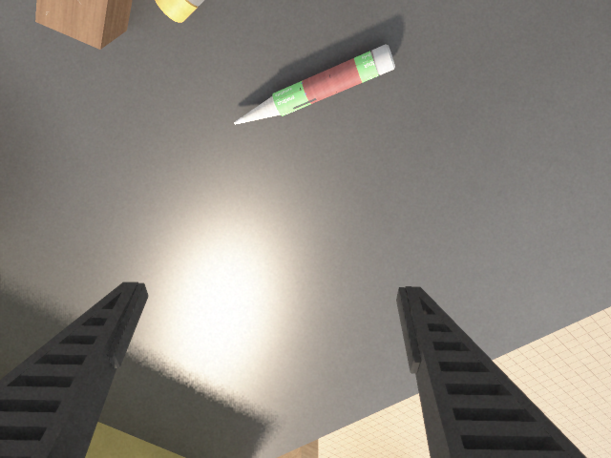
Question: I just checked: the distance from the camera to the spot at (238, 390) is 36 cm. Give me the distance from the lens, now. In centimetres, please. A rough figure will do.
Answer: 36 cm

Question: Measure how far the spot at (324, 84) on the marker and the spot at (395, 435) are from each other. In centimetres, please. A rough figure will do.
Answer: About 151 cm

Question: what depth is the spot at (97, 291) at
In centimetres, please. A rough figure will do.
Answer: About 29 cm

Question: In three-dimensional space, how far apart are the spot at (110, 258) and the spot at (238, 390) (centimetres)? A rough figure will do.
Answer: About 16 cm

